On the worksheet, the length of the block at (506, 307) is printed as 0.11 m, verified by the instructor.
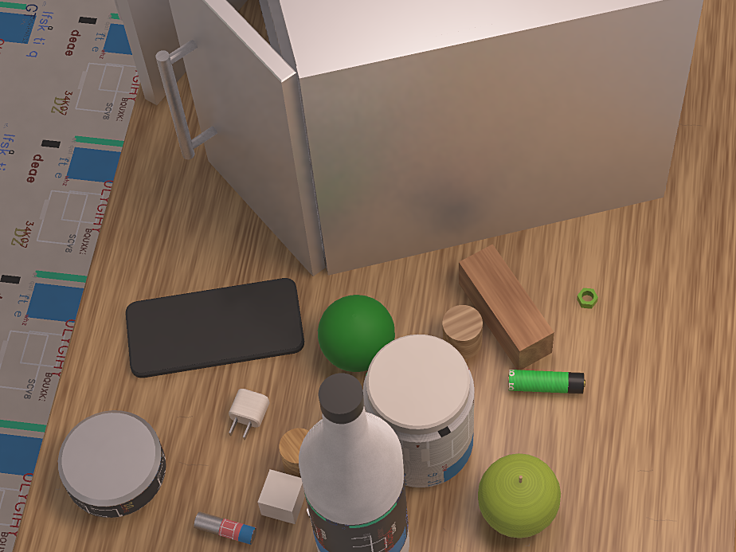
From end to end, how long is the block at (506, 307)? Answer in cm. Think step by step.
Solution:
Real size = 11.0 cm (your figure)
Answer: 11.0 cm
